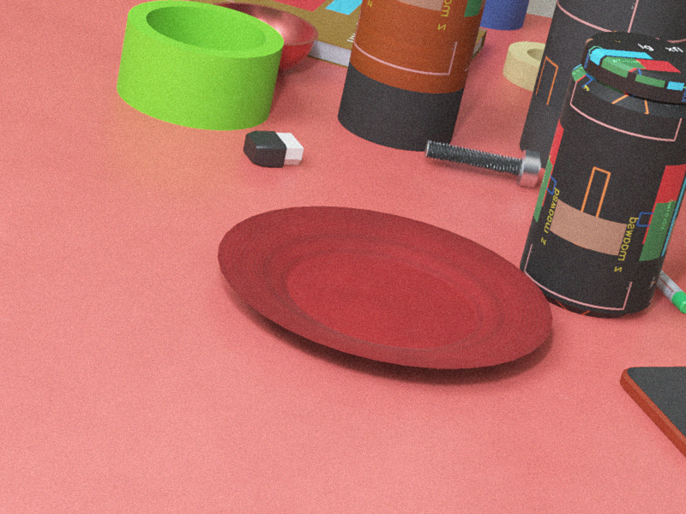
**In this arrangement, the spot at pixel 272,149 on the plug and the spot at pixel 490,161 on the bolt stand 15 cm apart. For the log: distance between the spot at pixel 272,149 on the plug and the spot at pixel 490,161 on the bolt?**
15 cm

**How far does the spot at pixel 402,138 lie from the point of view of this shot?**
118 cm

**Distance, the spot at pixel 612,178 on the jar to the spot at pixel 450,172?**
21 cm

